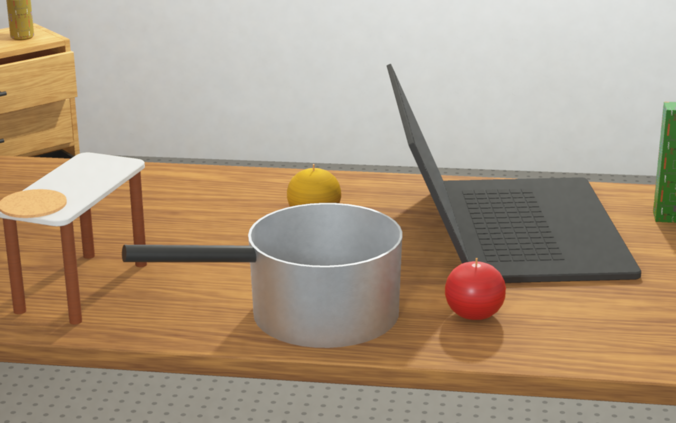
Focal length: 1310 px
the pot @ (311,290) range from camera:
1.63 m.
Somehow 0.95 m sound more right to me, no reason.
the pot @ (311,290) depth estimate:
1.63 m.
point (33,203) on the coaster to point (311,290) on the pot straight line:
0.38 m.
